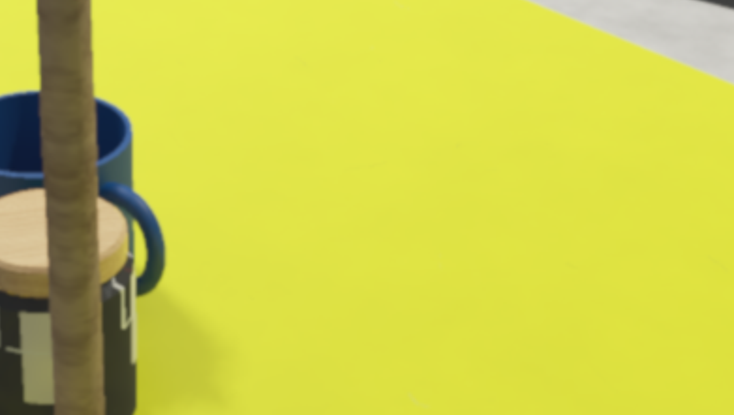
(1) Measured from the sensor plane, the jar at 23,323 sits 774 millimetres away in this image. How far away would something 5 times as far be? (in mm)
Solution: 3870
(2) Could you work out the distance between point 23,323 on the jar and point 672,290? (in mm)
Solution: 349
